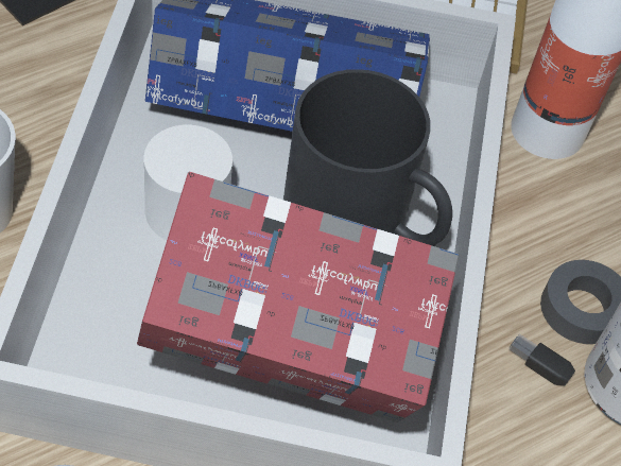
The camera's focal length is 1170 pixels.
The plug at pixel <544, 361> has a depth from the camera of 81.9 centimetres.
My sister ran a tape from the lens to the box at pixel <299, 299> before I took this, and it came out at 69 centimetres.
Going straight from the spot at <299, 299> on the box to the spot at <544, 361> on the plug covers 22.1 centimetres.
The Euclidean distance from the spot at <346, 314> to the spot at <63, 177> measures 23.3 centimetres.
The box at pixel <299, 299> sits 69 centimetres from the camera.
